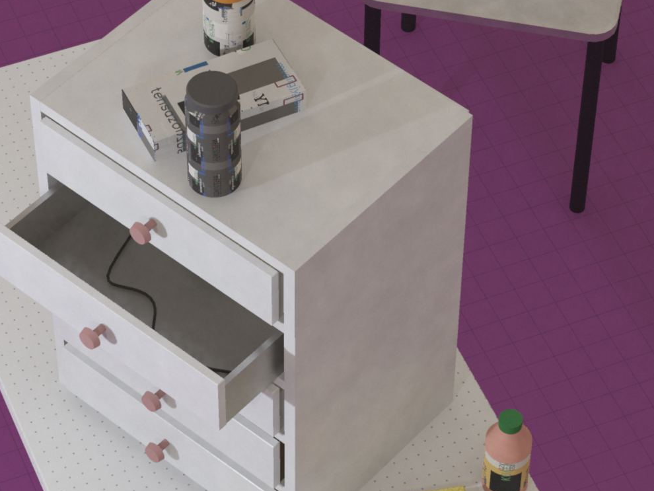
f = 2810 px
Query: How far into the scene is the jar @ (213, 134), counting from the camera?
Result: About 311 centimetres.
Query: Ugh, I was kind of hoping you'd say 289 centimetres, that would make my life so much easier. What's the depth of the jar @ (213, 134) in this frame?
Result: That's 311 centimetres.
